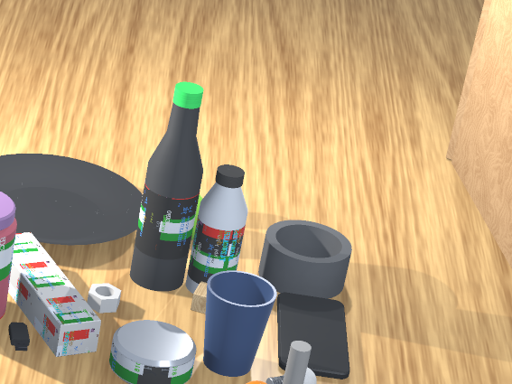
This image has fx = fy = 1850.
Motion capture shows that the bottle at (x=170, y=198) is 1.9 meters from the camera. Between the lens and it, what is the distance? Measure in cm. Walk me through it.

Distance from the camera = 190.0 cm (from the question)
There's nothing to calculate: the depth is 190.0 cm.
